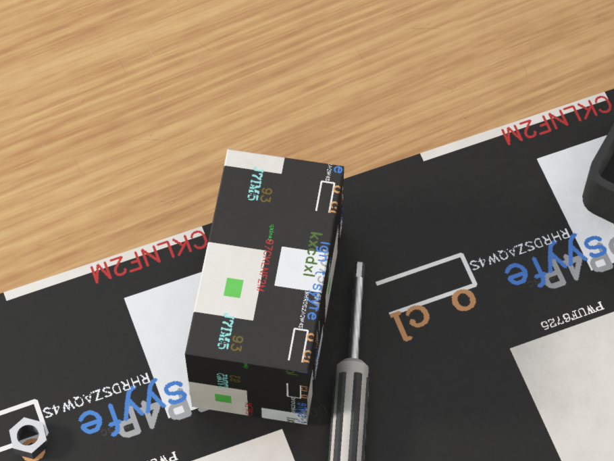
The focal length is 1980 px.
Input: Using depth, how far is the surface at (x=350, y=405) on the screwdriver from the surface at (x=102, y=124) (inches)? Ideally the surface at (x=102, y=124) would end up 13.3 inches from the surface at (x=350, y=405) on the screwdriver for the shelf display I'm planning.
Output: Approx. 9.7 inches.
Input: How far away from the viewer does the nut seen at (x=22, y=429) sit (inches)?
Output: Approx. 44.1 inches.
